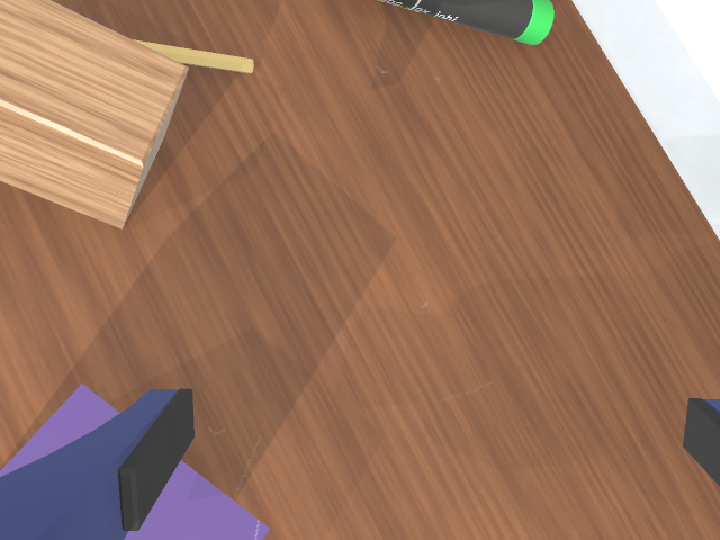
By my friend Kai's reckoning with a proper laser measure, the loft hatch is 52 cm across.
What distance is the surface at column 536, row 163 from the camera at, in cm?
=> 27.3 cm
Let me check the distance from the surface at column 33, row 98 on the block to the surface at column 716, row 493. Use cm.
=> 25.6 cm
